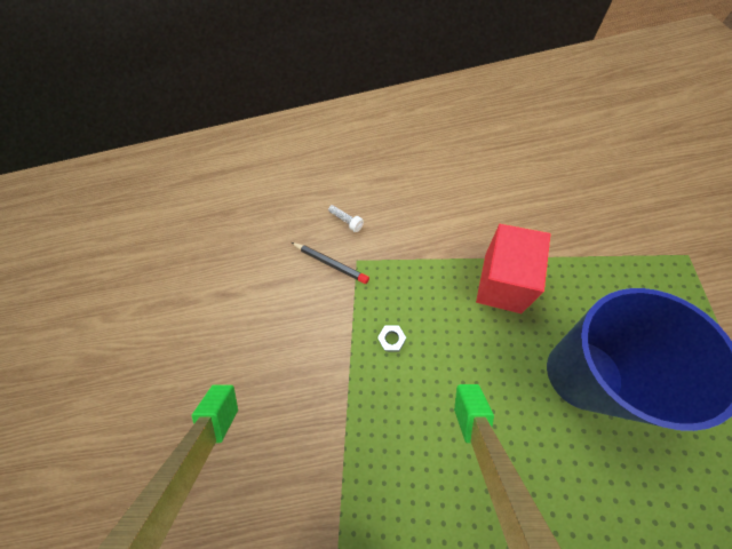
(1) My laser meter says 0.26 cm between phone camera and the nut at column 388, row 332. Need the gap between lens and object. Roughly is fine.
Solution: 0.26 cm can't be right. It looks like about 0.26 meters.
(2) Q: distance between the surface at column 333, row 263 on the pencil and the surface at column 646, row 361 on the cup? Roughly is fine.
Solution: 0.24 meters
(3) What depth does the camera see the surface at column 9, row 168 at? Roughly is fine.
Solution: 0.62 meters
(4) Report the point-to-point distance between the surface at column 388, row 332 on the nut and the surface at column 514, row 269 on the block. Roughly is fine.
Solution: 0.11 meters
